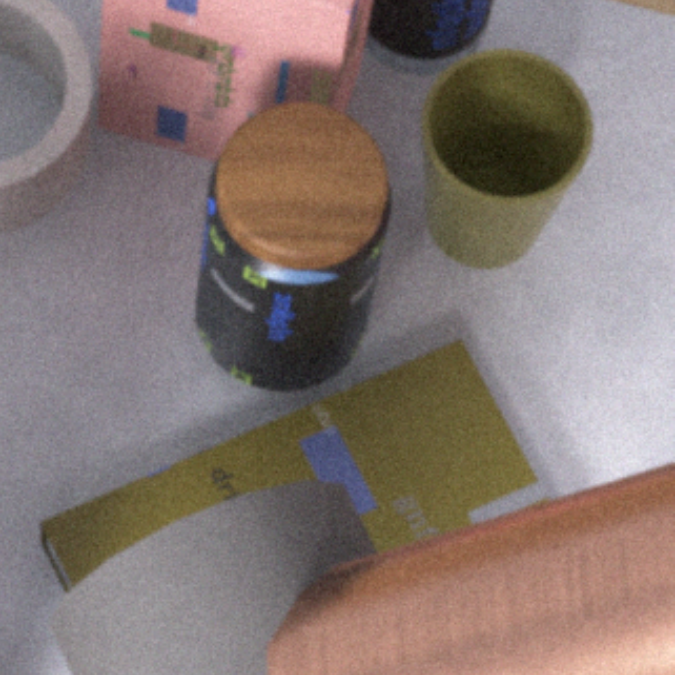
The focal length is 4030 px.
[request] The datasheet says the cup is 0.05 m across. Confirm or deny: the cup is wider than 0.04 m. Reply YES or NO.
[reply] YES.
